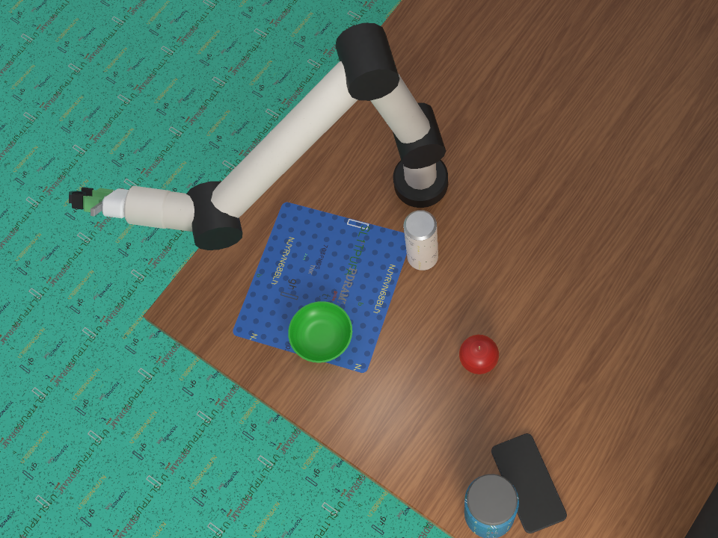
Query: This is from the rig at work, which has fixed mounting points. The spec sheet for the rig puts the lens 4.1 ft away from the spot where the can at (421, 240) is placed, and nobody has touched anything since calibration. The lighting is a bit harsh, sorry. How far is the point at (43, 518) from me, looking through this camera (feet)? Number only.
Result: 5.9
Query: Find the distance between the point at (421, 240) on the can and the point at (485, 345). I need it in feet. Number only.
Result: 0.5
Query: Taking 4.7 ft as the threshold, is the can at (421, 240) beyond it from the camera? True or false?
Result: False.
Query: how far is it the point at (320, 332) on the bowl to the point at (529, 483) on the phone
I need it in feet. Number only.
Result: 1.1
